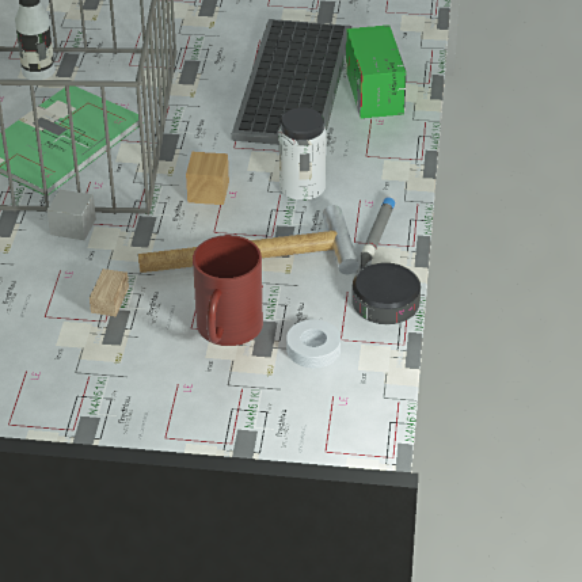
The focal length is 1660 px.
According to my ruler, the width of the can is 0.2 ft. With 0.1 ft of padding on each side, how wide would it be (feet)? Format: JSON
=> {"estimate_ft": 0.4}
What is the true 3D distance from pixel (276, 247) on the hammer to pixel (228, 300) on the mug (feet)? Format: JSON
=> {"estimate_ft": 0.4}
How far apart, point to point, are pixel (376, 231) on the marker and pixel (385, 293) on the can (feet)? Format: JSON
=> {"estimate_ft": 0.4}
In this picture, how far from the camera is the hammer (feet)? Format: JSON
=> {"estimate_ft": 5.2}
